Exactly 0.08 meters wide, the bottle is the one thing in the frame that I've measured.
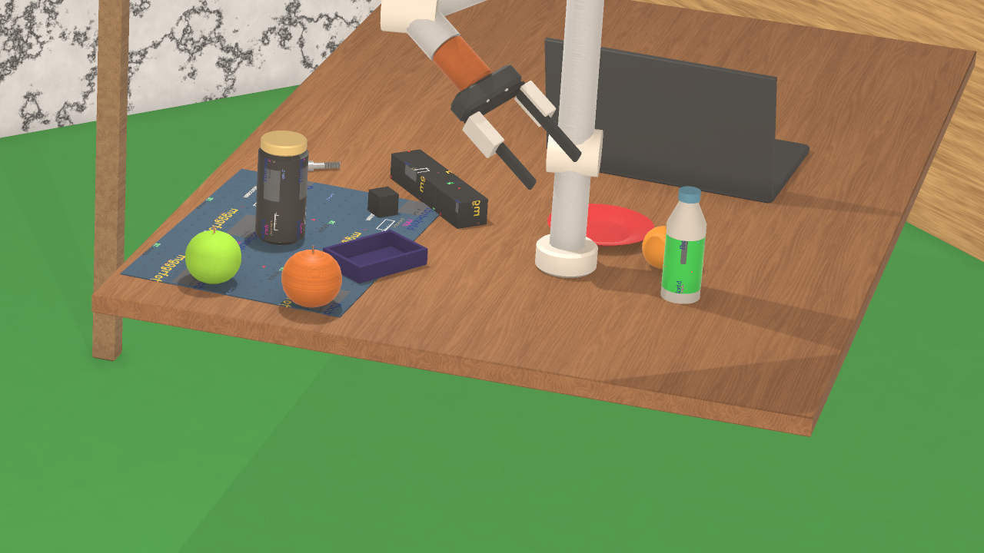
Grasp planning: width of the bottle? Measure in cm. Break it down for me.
True size = 8.0 cm, as given
No estimate is needed, so the answer is 8.0 cm.
